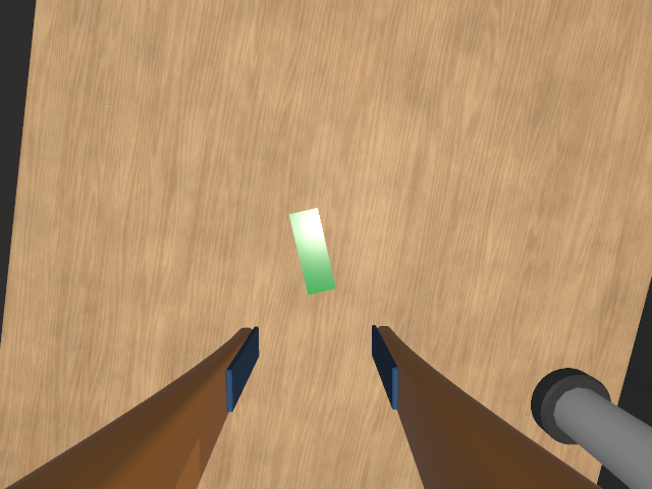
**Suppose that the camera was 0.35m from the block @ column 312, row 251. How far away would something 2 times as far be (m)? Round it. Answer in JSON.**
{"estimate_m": 0.7}

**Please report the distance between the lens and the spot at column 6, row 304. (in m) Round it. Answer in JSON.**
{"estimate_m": 0.39}

